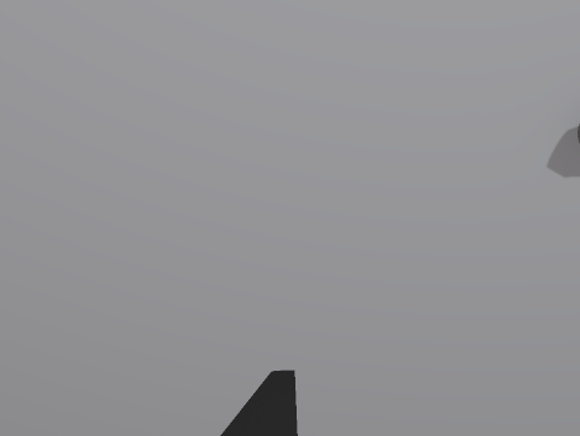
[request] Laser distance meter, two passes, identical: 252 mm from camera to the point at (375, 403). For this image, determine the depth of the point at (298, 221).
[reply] Approximately 212 mm
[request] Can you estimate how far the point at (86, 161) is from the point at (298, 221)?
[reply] Approximately 55 mm
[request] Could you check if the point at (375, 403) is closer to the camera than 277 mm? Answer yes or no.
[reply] Yes
